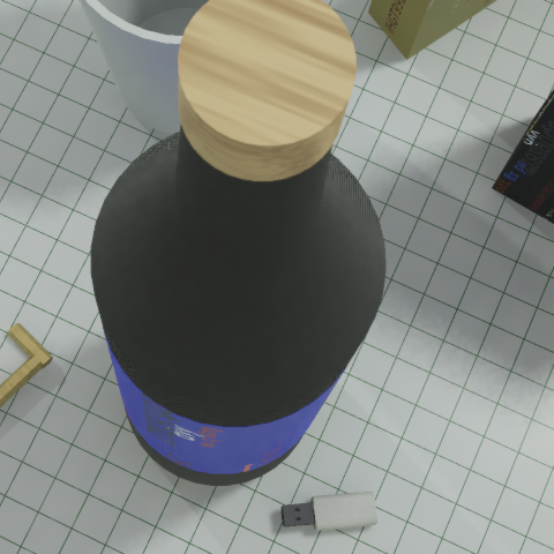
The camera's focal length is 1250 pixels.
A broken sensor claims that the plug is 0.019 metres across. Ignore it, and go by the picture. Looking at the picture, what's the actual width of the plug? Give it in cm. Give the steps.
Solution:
Distance from the camera ≈ 47.6 cm
Edge pixels: (327, 496), (330, 529)
Span in the image = √((330 - 327)² + (529 - 496)²) = 33 px
Real span = distance from the camera × span in the image / focal length = 47.6 × 33 / 1250 = 1.3 cm
